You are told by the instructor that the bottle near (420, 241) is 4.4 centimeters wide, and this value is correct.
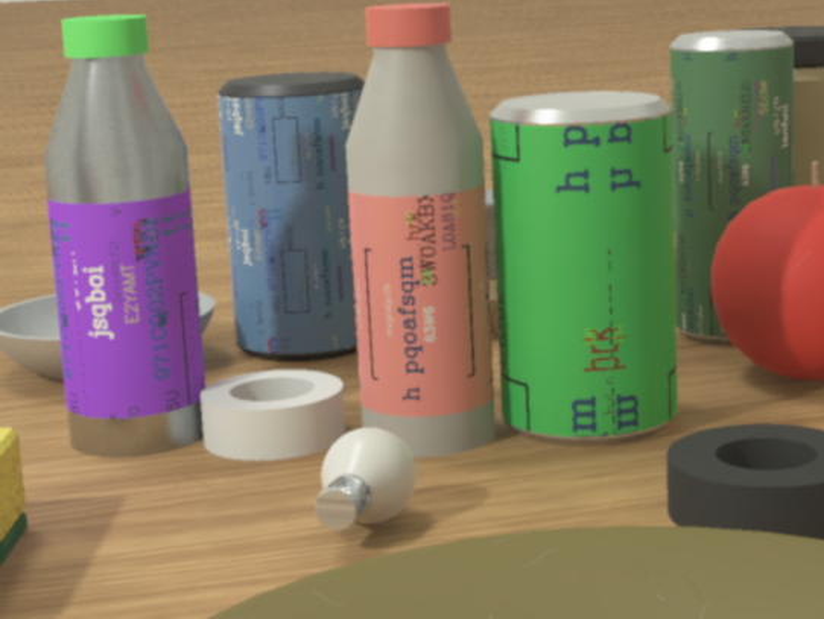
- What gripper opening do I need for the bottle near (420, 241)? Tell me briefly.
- You said it's 4.4 centimeters.
